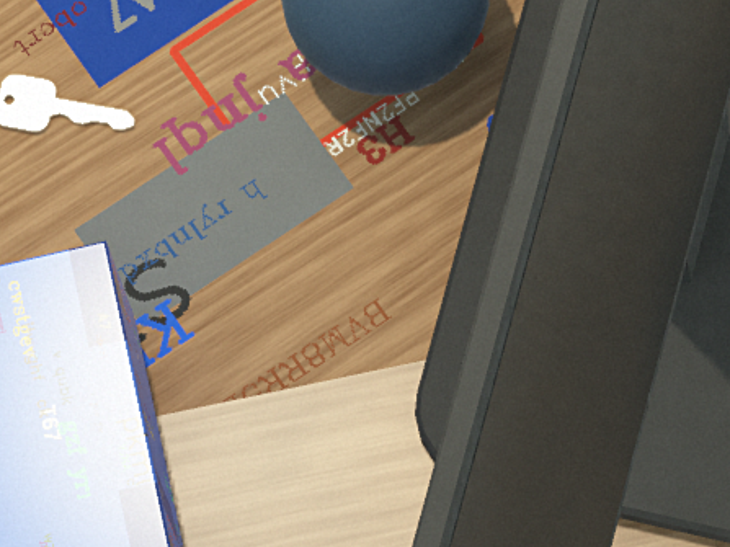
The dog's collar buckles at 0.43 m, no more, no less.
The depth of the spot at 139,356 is 2.04 m.
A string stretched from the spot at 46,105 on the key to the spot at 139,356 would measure 0.11 m.
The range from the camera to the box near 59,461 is 1.97 m.
